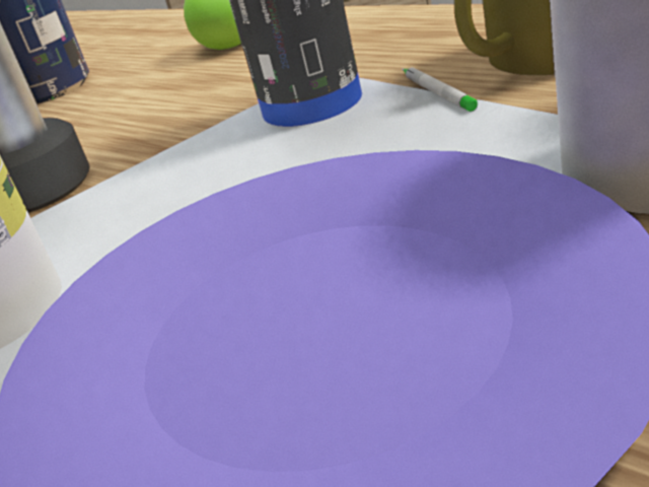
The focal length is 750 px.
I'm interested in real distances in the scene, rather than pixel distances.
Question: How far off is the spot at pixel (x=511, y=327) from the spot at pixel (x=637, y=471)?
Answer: Roughly 6.4 centimetres.

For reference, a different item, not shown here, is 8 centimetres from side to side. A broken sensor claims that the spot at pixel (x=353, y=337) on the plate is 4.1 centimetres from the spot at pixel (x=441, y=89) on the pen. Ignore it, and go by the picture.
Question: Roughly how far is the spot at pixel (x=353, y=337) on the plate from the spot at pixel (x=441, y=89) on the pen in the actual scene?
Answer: Roughly 21.7 centimetres.

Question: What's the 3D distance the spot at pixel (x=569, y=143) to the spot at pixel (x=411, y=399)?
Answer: Roughly 14.1 centimetres.

